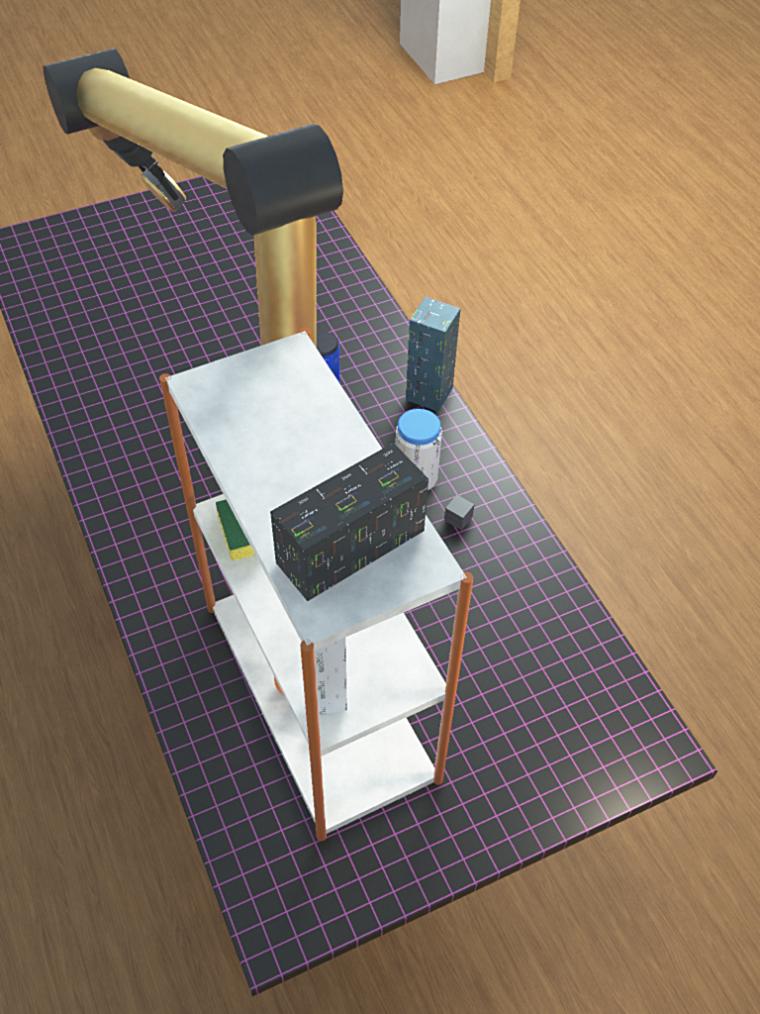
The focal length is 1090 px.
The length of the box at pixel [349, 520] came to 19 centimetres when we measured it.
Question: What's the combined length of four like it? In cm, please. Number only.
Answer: 76

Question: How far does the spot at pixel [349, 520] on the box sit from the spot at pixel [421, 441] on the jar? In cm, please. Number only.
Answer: 75.4

